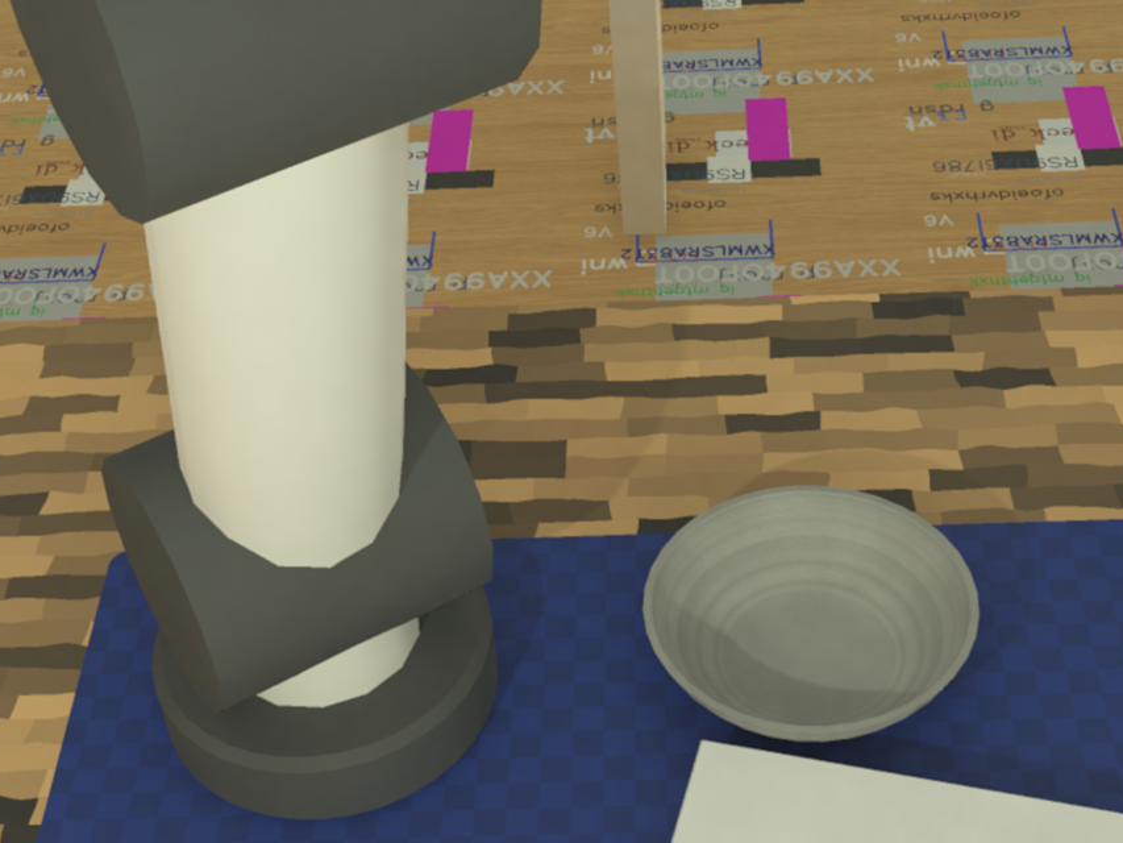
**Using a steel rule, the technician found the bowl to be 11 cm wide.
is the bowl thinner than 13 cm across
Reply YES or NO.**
YES

